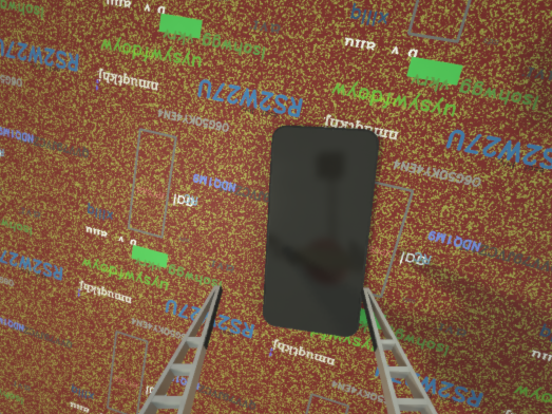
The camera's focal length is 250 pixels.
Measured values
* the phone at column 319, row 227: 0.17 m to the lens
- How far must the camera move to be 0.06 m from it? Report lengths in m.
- 0.11 m
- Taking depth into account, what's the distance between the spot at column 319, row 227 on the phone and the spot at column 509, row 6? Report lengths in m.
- 0.175 m
